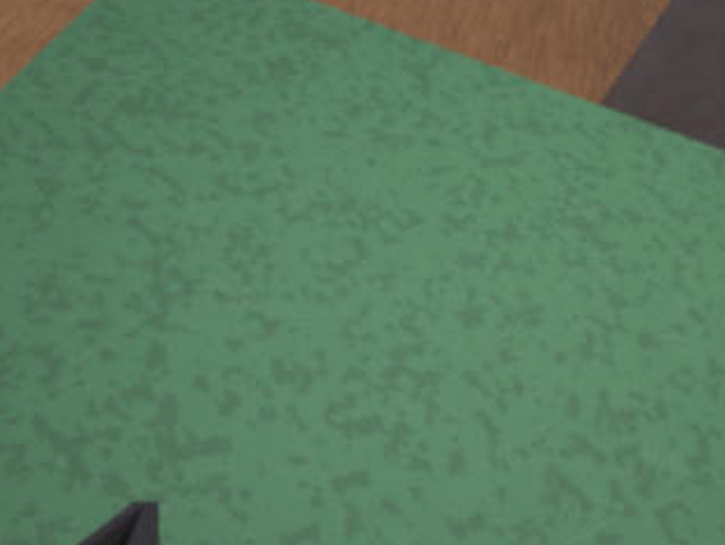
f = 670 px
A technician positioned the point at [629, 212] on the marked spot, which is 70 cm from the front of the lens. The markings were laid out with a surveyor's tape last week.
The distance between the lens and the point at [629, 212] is 70 cm.
